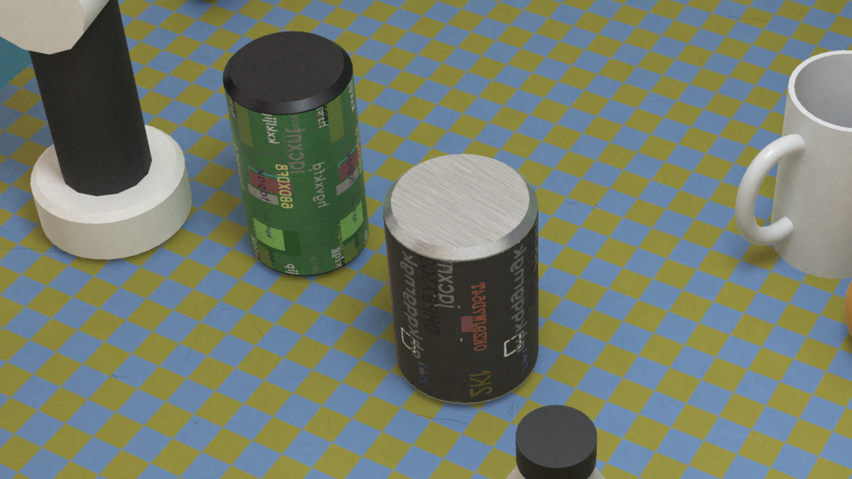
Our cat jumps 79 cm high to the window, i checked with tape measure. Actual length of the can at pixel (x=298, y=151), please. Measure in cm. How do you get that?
Depth ≈ 91.4 cm
Edge pixels: (280, 32), (321, 273)
Size in the image = √((321 − 280)² + (273 − 32)²) = 244 px
Focal length ≈ 1730 px
True size = depth × size in the image ÷ focal length = 91.4 × 244 ÷ 1730 = 12.9 cm
